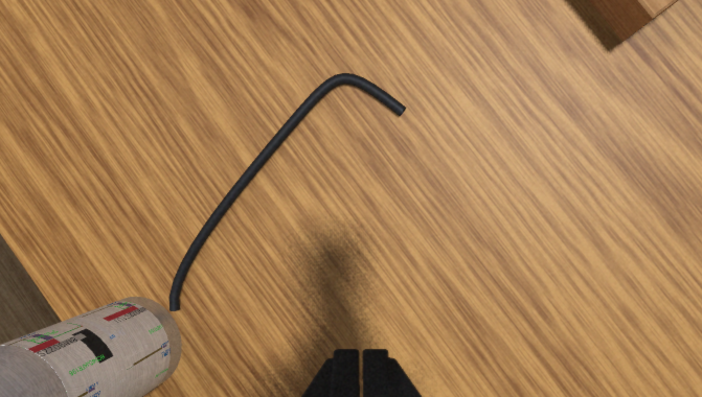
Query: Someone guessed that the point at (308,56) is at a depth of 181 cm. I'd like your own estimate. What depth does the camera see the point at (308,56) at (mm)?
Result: 328 mm
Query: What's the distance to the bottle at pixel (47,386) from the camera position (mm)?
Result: 245 mm
